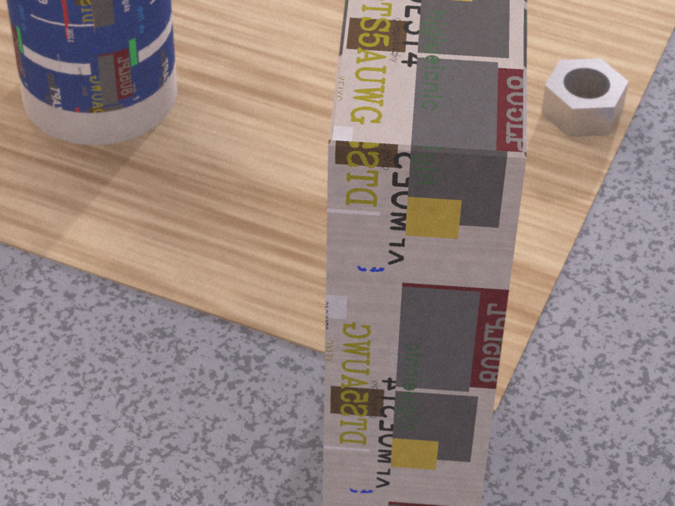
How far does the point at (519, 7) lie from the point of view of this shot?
0.377 meters

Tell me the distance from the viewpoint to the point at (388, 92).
0.358 meters

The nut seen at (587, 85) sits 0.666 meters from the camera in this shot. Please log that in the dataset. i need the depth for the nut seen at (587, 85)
0.666 meters

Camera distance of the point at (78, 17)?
0.603 meters

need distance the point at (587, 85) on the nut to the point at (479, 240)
0.286 meters

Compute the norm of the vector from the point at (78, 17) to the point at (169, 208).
0.076 meters

